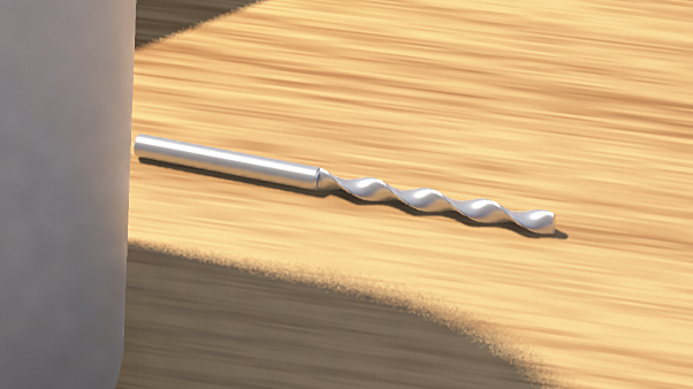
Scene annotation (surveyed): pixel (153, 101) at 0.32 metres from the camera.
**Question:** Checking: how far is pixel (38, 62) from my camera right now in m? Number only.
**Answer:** 0.243

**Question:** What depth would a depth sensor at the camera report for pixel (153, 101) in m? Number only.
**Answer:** 0.32

